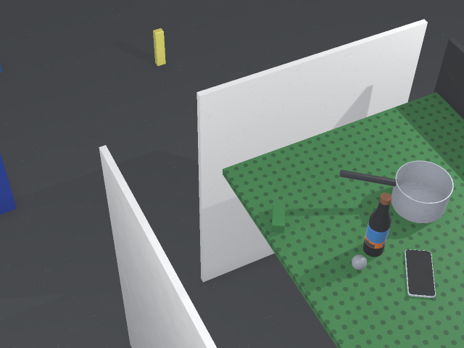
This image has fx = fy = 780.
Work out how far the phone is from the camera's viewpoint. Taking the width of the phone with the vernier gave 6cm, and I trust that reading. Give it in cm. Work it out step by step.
Real span = 6.0 cm (from the question)
Edges: (406, 274), (432, 272)
Span in the image = √((432 - 406)² + (274 - 272)²) = 26 px
Distance = focal length · real span / span in the image = 780 · 6.0 / 26 = 180.0 cm
